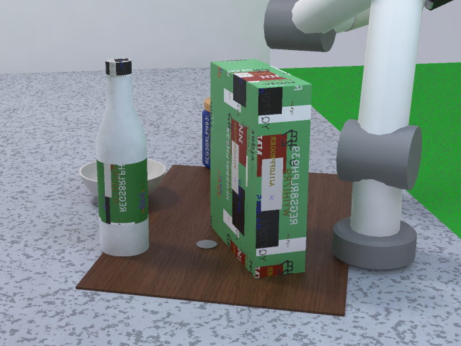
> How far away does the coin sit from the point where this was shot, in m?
0.983 m
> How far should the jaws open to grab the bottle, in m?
0.058 m
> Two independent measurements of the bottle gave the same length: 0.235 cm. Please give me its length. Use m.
I think there's been a mix-up: it looks like 0.235 m, not 0.235 cm.
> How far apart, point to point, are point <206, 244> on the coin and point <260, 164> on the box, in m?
0.169 m
